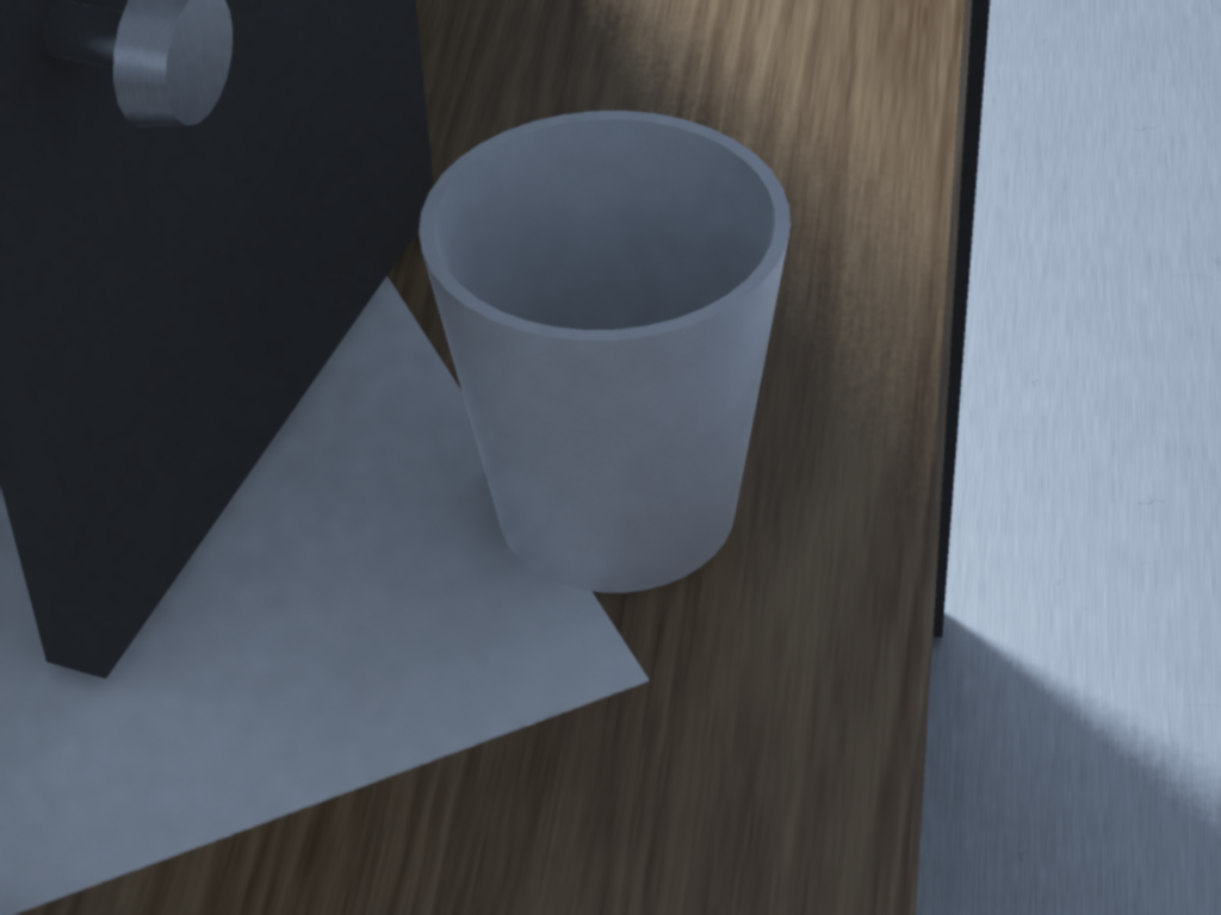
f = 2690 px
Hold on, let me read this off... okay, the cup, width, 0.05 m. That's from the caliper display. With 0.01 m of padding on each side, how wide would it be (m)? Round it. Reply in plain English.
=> It works out to 0.07 m.
